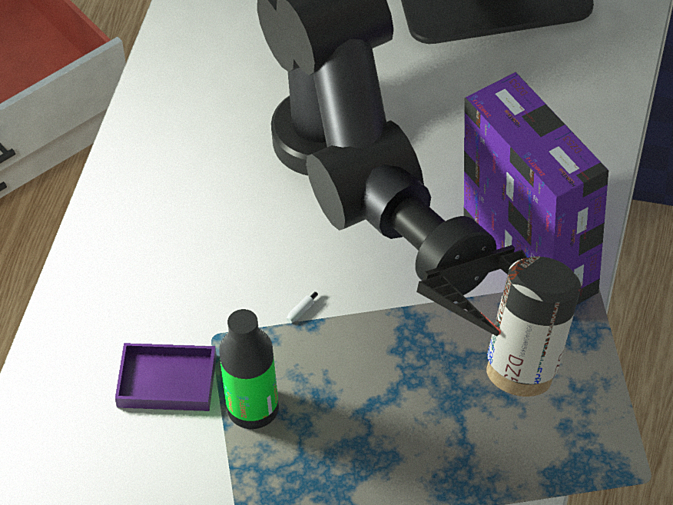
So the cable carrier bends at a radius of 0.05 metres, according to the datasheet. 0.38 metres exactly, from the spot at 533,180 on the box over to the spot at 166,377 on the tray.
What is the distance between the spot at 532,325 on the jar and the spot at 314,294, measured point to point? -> 0.31 metres
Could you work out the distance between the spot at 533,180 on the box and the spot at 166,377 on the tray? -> 0.38 metres
